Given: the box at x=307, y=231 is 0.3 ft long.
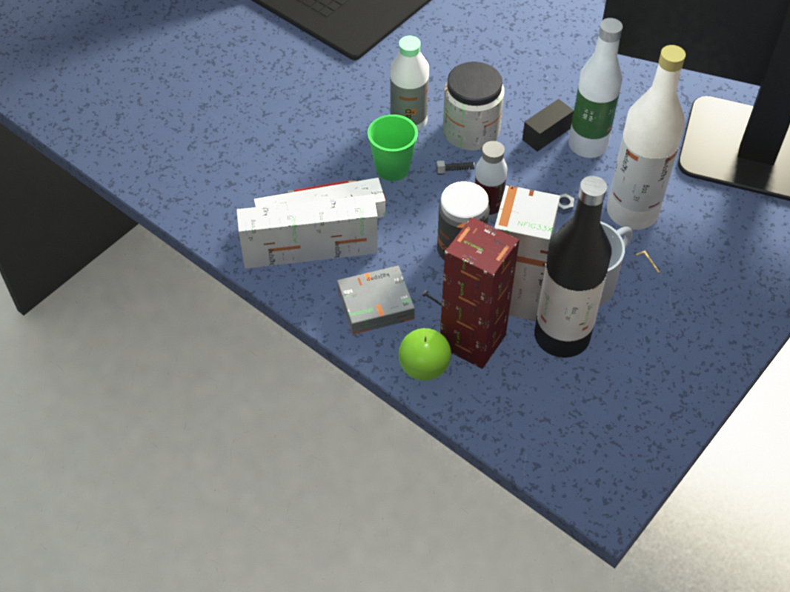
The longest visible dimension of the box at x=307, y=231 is 0.3 ft.
